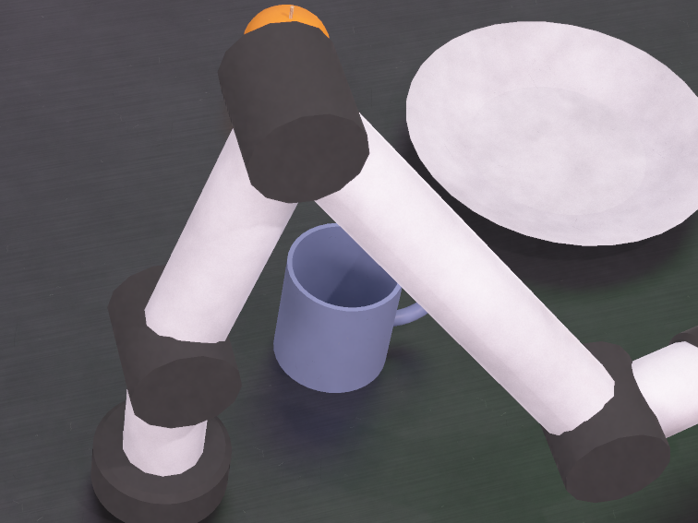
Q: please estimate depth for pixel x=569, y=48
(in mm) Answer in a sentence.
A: The camera is 1558 millimetres from pixel x=569, y=48.
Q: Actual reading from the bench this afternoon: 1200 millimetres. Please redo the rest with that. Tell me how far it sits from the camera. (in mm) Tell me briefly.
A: 1200 millimetres from the camera.
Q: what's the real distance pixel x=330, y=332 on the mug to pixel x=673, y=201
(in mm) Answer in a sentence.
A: I get 235 millimetres.
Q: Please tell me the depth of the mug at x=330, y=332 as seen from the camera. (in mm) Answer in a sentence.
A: It's 994 millimetres away.
